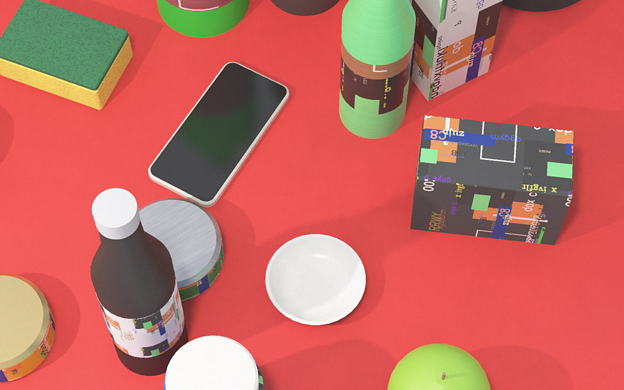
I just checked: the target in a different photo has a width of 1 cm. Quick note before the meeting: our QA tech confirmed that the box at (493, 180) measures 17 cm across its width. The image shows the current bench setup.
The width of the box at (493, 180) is 17 cm.
